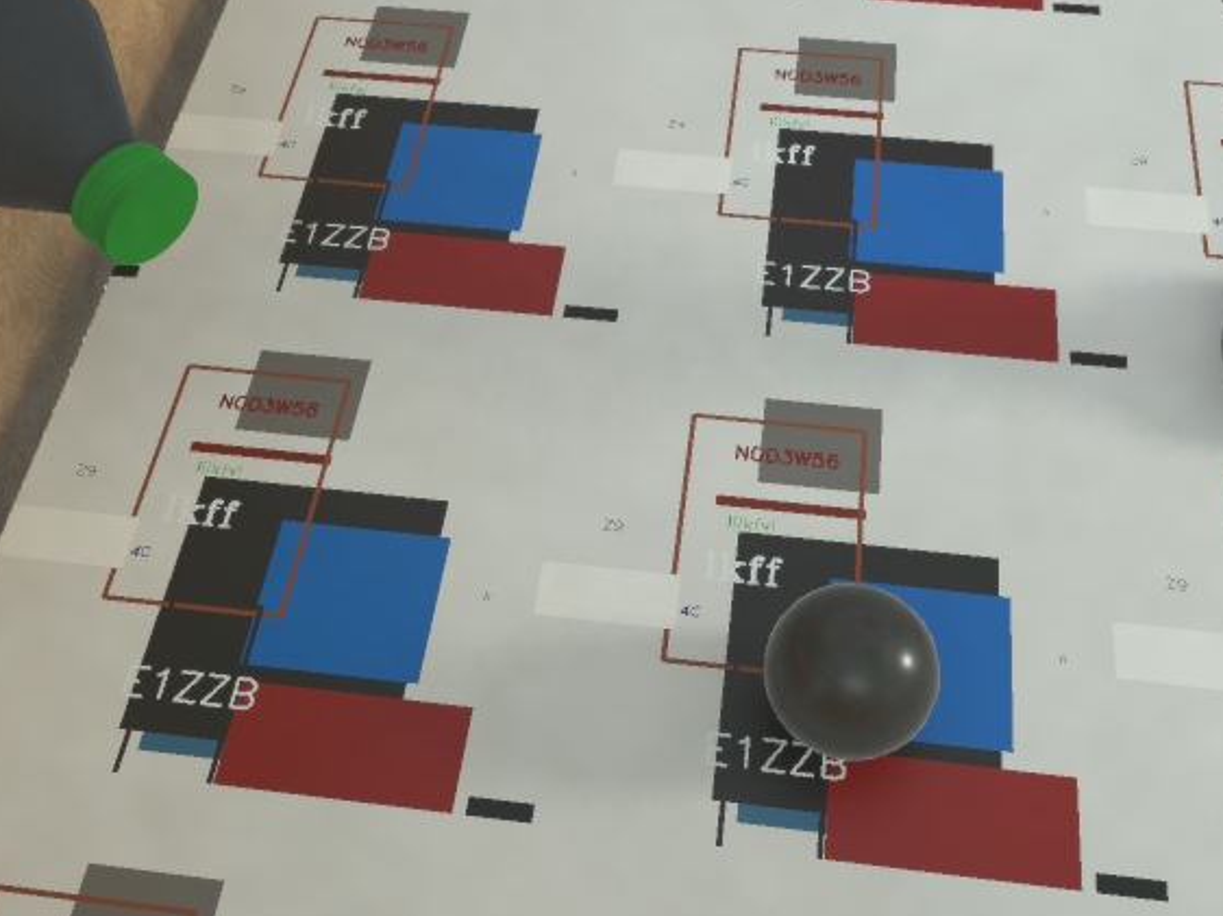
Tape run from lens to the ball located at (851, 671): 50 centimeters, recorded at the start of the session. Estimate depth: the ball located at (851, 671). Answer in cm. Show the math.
Distance from the camera = 50.0 cm (from the question)
There's nothing to calculate: the depth is 50.0 cm.
